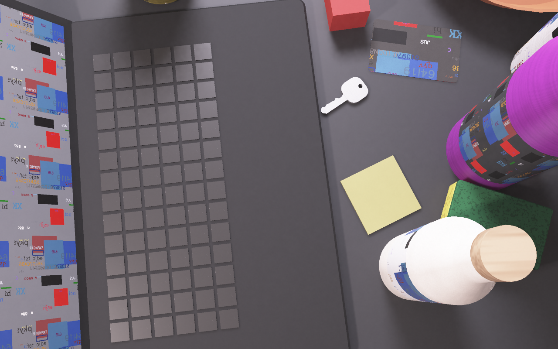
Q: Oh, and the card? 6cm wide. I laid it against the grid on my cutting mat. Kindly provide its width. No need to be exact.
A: No need to estimate: it's 6cm.
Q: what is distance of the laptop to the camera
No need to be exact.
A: The camera is 62cm from the laptop.
